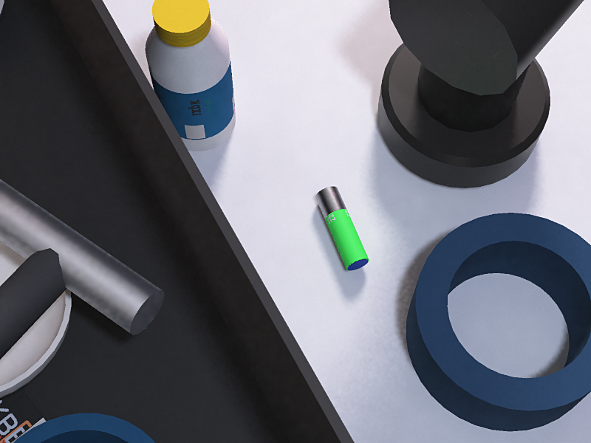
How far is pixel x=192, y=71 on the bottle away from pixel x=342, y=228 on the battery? 12.5cm
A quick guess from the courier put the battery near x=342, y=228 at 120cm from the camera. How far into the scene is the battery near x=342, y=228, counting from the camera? 57.3cm
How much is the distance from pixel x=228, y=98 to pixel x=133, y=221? 9.2cm
